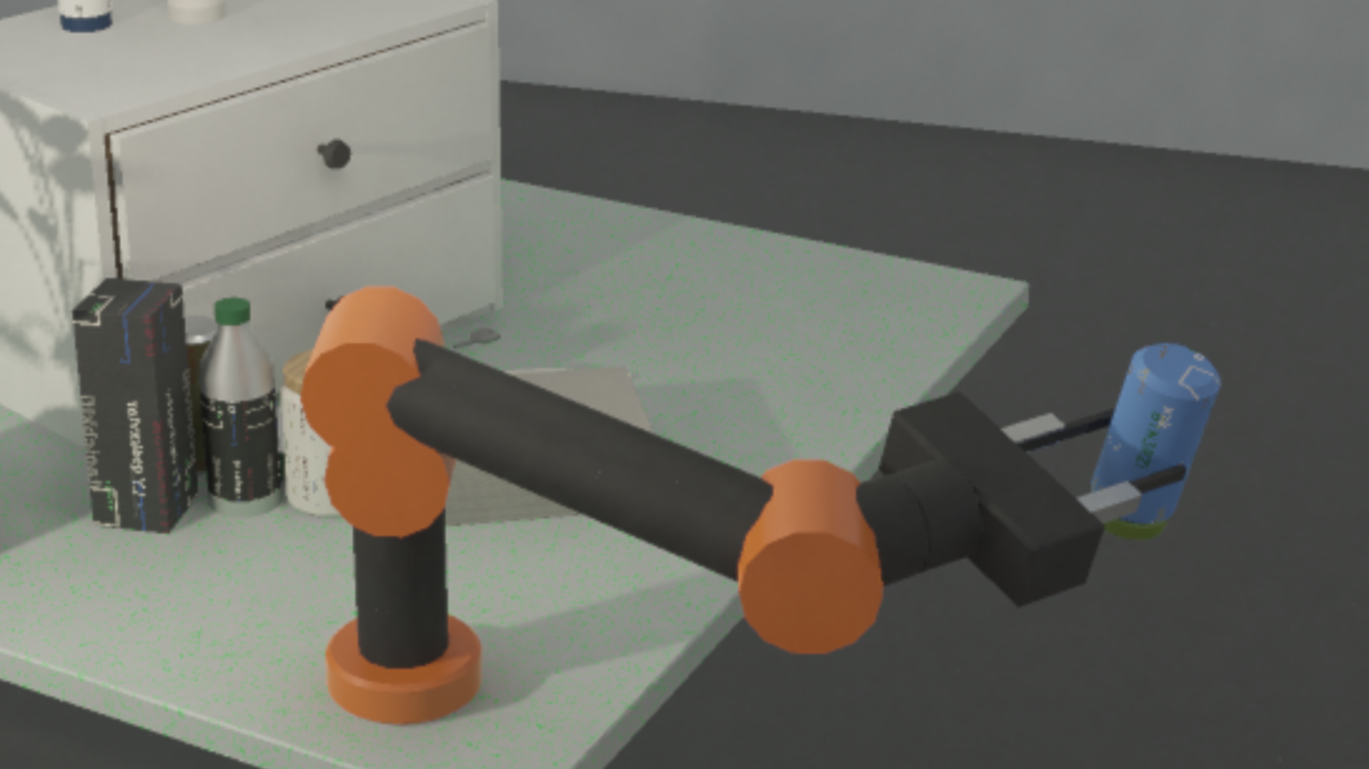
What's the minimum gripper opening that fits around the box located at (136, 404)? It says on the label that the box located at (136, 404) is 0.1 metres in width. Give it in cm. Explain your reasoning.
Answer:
Real span ≈ 10.0 cm, as given
So the width is 10.0 cm.
